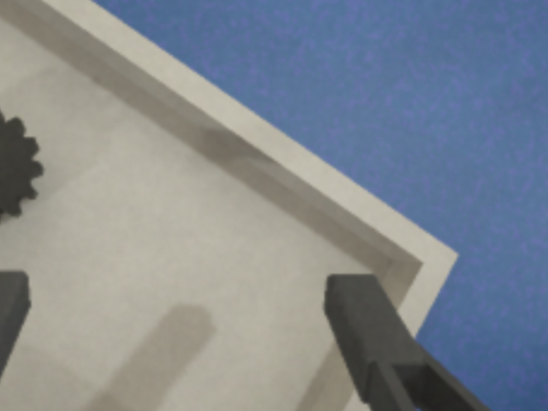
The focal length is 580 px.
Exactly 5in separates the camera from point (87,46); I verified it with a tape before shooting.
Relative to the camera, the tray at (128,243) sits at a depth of 5in.
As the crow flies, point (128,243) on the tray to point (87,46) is 2in.
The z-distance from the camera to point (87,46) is 5in.
